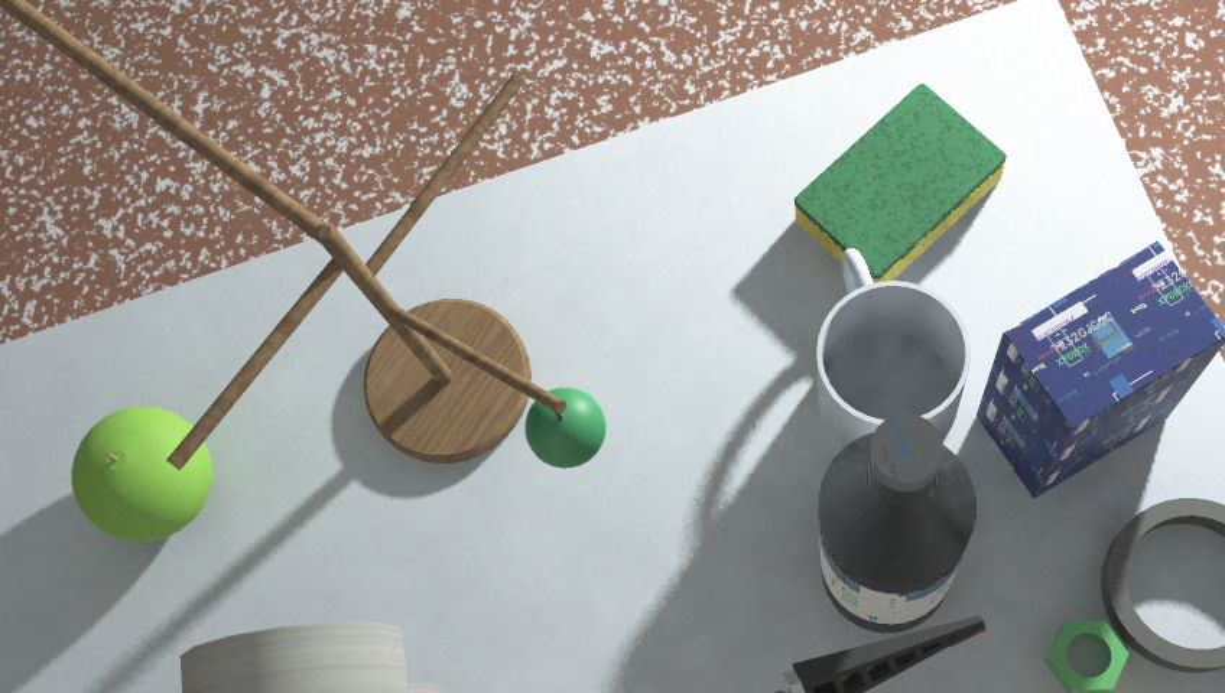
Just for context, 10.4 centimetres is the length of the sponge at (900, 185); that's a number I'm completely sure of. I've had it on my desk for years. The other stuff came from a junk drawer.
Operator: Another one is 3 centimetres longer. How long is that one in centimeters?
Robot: 13.4 centimetres.
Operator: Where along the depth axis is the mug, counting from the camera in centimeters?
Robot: 86.2 centimetres.
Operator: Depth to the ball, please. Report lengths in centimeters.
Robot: 71.6 centimetres.
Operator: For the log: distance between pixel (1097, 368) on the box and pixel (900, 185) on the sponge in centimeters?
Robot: 19.6 centimetres.
